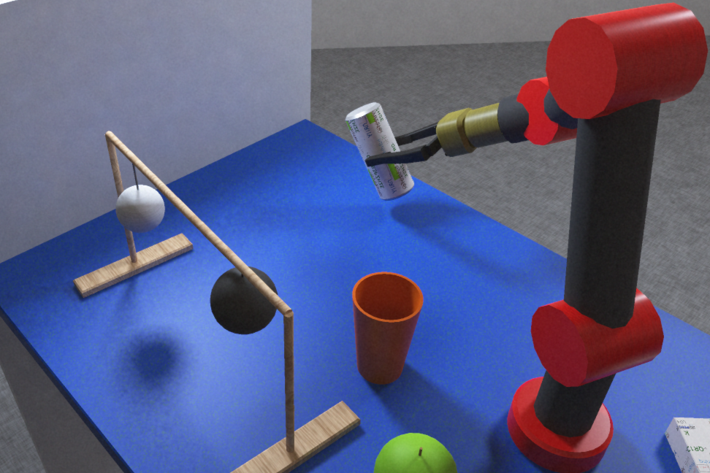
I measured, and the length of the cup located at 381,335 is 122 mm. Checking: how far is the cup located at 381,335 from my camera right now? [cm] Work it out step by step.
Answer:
True span = 12.2 cm, as given
Edge pixels: (386, 272), (393, 381)
Apparent span = sqrt((393 - 386)^2 + (381 - 272)^2) = 109 px
Focal length ≈ 670 px
Depth = focal length * true span / apparent span = 670 * 12.2 / 109 = 75.0 cm
